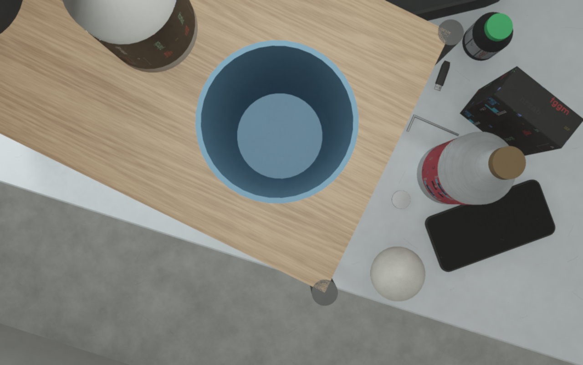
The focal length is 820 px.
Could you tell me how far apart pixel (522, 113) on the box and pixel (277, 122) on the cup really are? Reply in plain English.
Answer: About 40.9 centimeters.
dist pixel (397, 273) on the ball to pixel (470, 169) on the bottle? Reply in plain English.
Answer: I'd say 20.6 centimeters.
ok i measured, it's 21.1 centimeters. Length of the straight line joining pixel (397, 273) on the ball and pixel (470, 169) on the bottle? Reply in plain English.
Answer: I get 21.1 centimeters.
